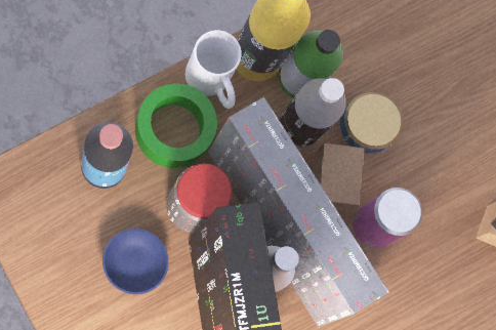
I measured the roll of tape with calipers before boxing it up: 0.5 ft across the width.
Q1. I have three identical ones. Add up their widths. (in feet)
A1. 1.5 ft.

